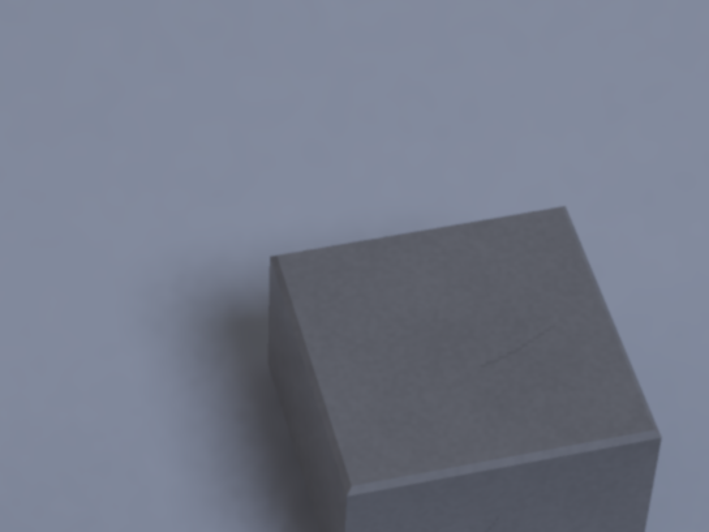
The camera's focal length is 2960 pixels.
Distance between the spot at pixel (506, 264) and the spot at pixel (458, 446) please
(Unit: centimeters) About 2.6 centimeters.
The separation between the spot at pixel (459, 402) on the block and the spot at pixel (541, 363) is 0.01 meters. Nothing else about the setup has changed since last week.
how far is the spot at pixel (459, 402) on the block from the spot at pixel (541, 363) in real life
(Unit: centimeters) 1 centimeter.
